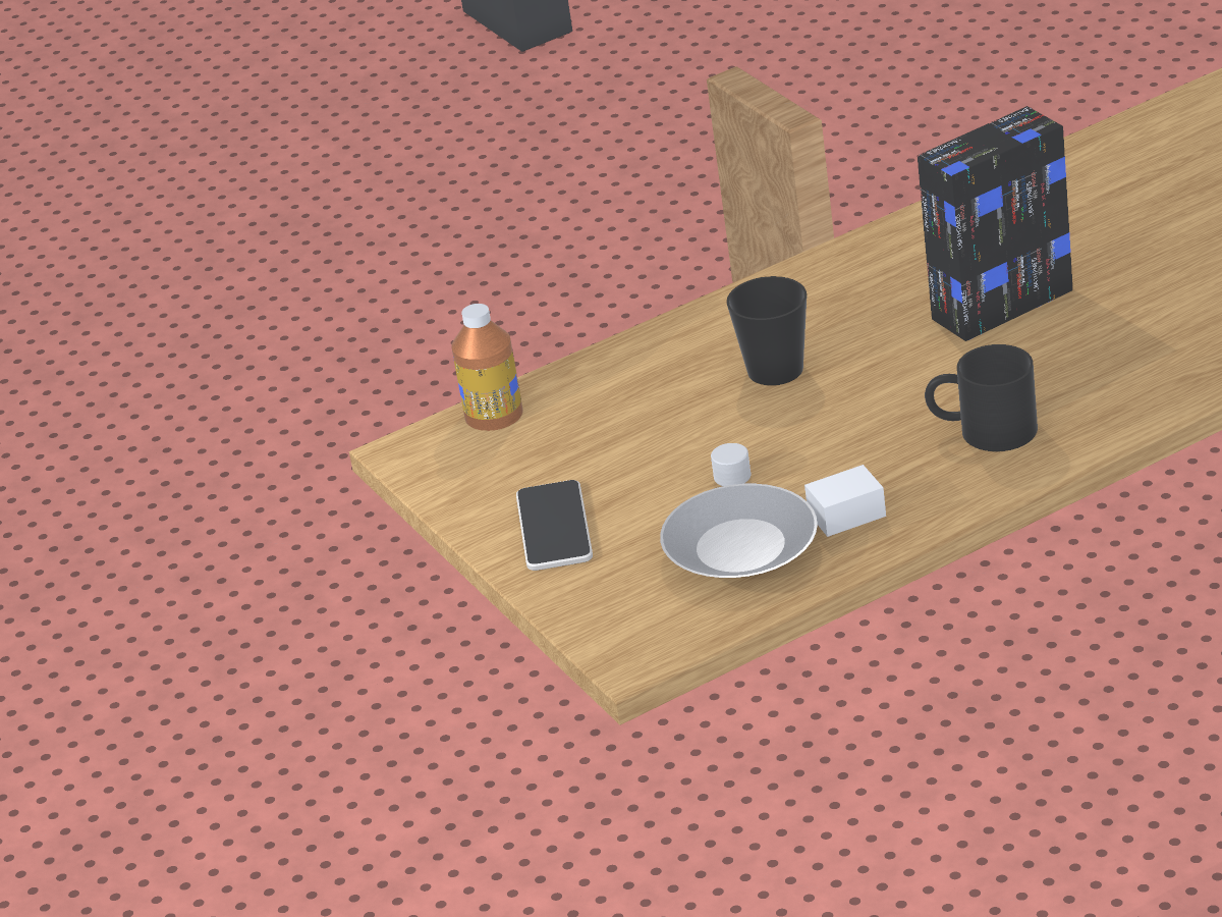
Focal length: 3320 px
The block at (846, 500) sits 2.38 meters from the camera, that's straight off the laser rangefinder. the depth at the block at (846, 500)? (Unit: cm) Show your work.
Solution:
Depth ≈ 238.0 cm (from the question)
There's nothing to calculate: the depth is 238.0 cm.
